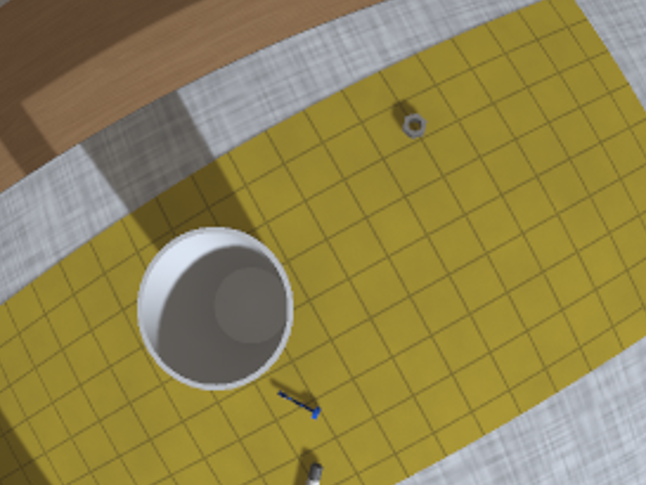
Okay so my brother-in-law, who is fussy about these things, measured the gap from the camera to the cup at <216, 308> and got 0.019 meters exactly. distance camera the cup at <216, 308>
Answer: It looks closer to 0.394 meters, so I'd double-check that 0.019 meters.
